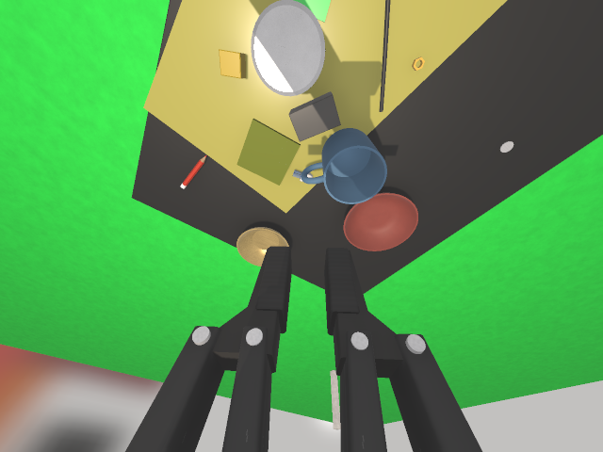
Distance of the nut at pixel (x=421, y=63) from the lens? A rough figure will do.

The nut at pixel (x=421, y=63) is at a depth of 0.29 meters.

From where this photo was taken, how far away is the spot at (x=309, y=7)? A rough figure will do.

The range from the camera to the spot at (x=309, y=7) is 0.26 meters.

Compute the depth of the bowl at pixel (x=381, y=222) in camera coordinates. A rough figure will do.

In camera coordinates, the bowl at pixel (x=381, y=222) has a depth of 0.46 meters.

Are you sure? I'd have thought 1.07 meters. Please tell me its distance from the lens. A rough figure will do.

The camera is separated from the bowl at pixel (x=381, y=222) by 0.46 meters.

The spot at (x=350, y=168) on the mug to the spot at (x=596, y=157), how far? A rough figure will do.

The direct distance between the spot at (x=350, y=168) on the mug and the spot at (x=596, y=157) works out to 1.45 meters.

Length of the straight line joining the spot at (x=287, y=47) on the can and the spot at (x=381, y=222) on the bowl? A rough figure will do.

The spot at (x=287, y=47) on the can and the spot at (x=381, y=222) on the bowl are 0.35 meters apart.

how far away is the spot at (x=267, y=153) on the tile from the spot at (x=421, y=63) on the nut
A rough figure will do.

A string stretched from the spot at (x=421, y=63) on the nut to the spot at (x=267, y=153) on the tile would measure 0.26 meters.

